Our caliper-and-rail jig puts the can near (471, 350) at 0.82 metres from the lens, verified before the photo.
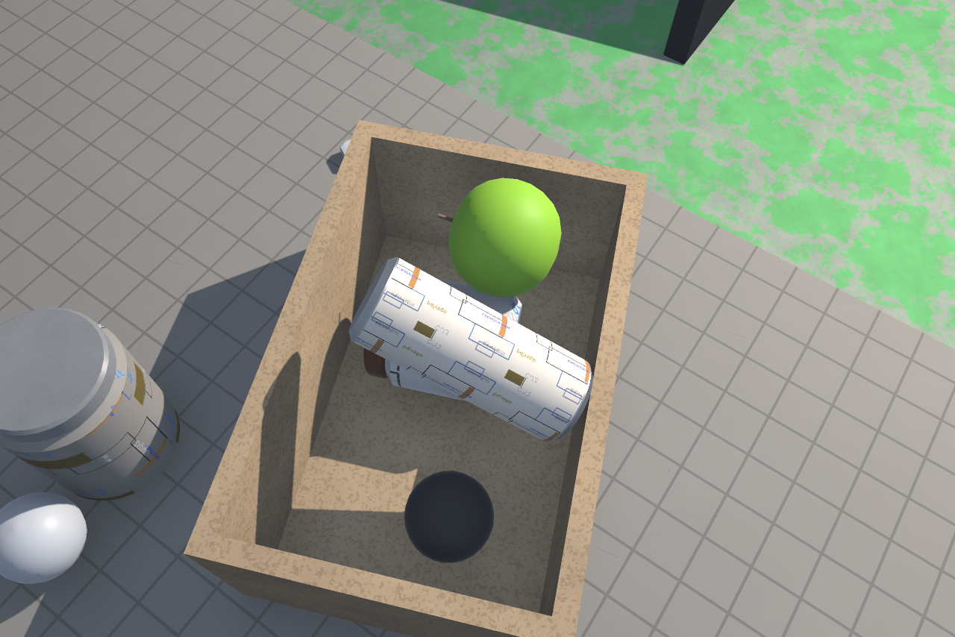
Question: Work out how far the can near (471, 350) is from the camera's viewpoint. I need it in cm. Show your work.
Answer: Depth = 82.0 cm, as given
Answer: 82.0 cm
